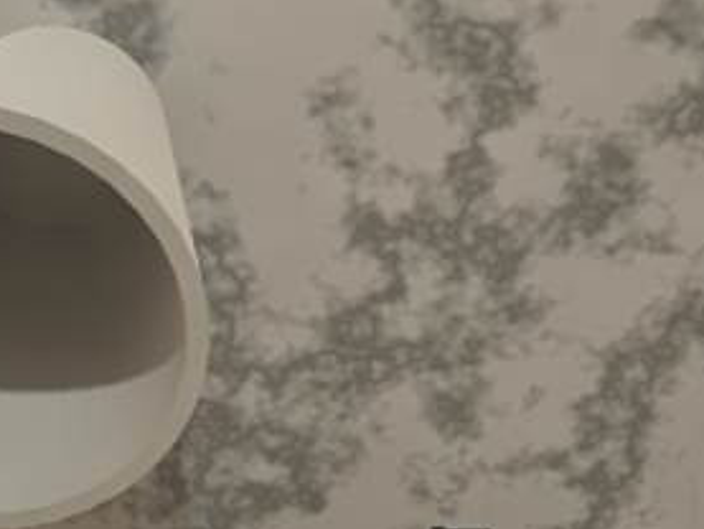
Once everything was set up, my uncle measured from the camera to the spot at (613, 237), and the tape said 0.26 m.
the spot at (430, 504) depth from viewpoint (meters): 0.291
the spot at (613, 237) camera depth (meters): 0.26
